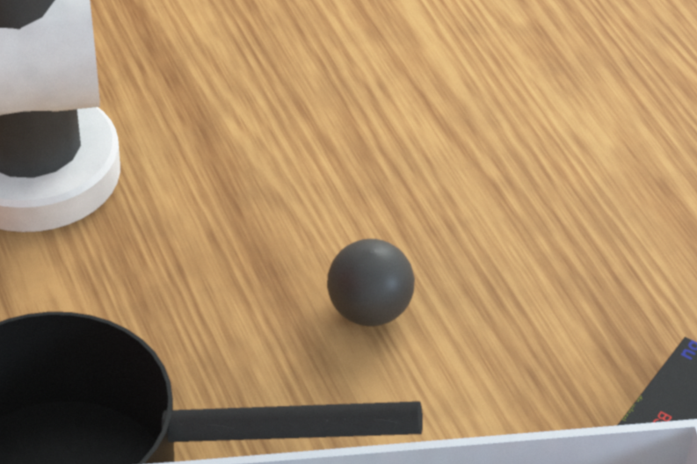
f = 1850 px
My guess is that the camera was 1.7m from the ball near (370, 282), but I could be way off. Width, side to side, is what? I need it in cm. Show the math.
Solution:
Distance ≈ 138.8 cm
Opposite edges: (331, 266), (411, 298)
Size in the image = √((411 − 331)² + (298 − 266)²) = 86 px
Physical size = distance × size in the image / focal length = 138.8 × 86 / 1850 = 6.5 cm
